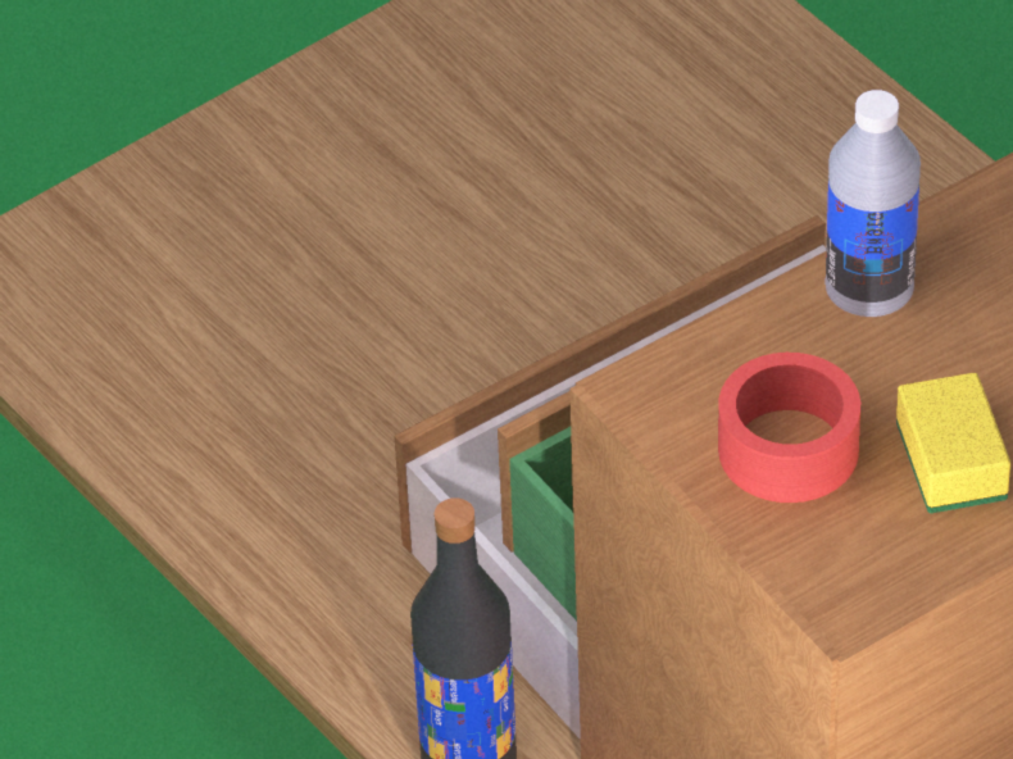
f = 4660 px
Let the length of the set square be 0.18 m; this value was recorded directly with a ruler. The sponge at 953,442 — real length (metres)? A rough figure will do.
0.1 m
